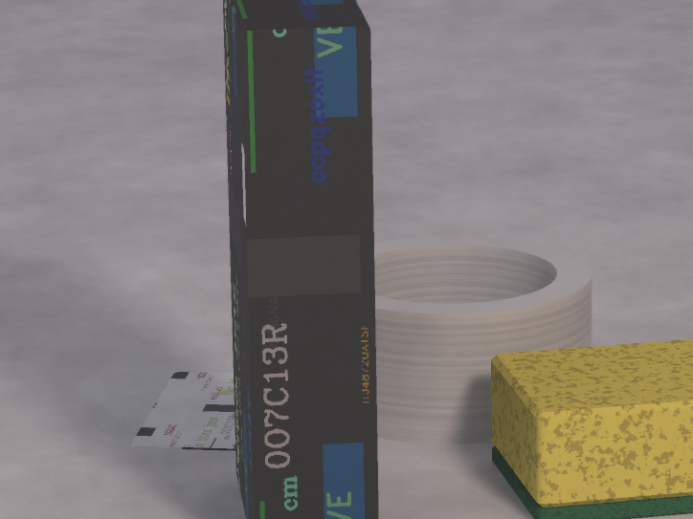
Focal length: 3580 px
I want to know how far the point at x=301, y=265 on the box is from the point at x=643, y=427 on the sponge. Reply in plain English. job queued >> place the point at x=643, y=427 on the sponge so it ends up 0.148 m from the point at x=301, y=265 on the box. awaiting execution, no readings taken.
~0.134 m

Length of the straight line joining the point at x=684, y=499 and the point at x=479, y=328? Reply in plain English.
~0.107 m

